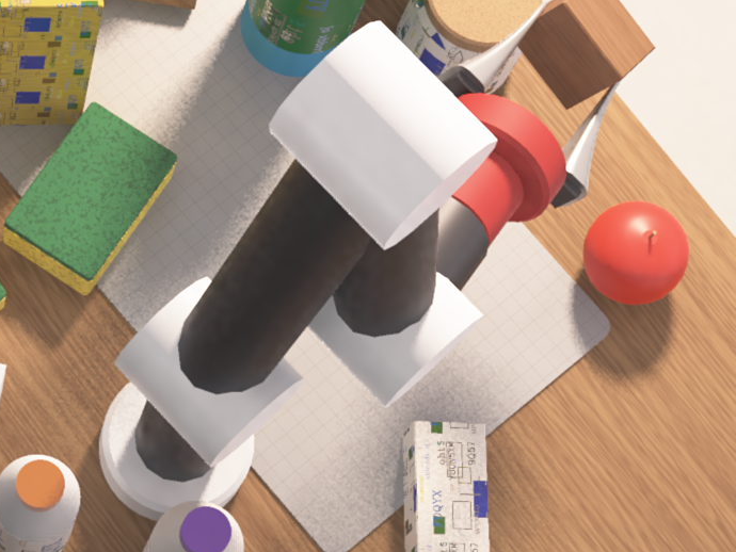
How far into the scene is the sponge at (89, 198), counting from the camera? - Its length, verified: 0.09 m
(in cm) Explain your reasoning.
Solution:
Real size = 9.0 cm (your figure)
Endpoints: (40, 265), (137, 129)
Size in the image = sqrt((137 - 40)^2 + (265 - 129)^2) = 167 px
Focal length: about 2390 px
Distance from the camera = focal length * real size / size in the image = 2390 * 9.0 / 167 = 128.8 cm
